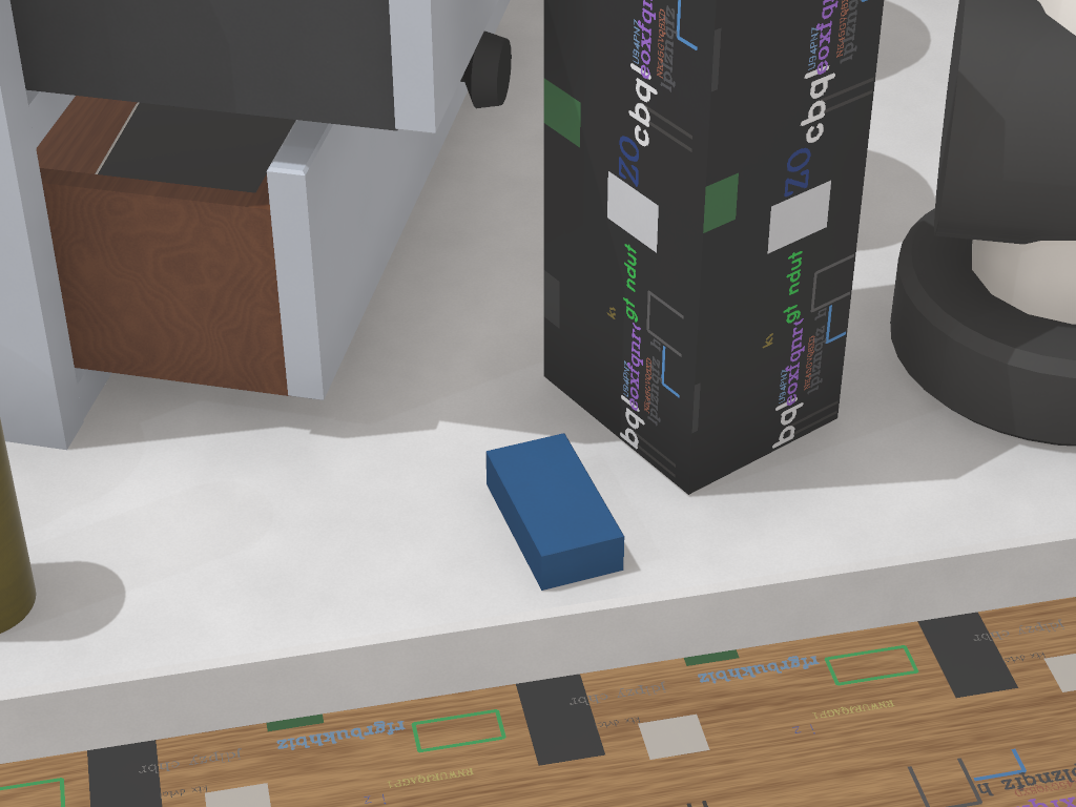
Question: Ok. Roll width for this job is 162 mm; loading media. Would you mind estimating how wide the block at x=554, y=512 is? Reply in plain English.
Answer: Width-wise, the block at x=554, y=512 comes in at 29 mm.

